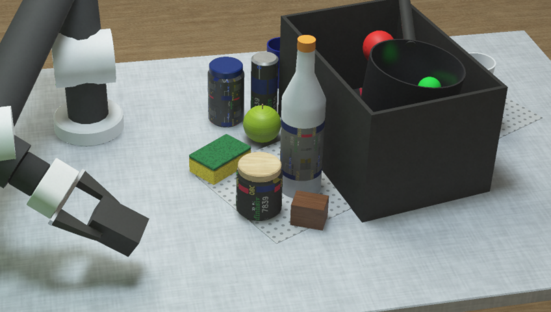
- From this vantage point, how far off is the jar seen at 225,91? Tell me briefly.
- Maybe 1.98 m.
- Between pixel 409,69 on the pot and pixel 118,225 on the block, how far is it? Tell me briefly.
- Approximately 0.63 m.
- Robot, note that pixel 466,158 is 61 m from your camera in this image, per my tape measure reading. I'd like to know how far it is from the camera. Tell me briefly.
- That 61 m doesn't fit this picture. I'd estimate 1.81 m.
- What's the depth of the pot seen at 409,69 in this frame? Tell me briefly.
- It's roughly 1.89 m from the lens.
